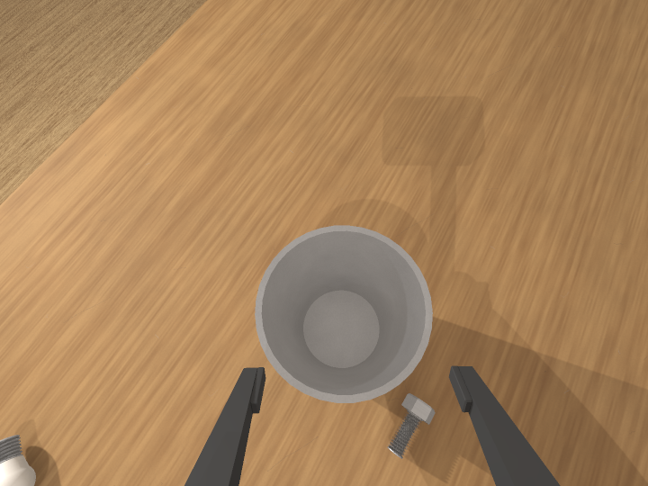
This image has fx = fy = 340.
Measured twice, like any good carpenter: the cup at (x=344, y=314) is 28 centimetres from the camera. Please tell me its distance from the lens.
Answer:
Based on your figure, 28 centimetres.
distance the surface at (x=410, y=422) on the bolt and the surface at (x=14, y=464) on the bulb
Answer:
28 centimetres
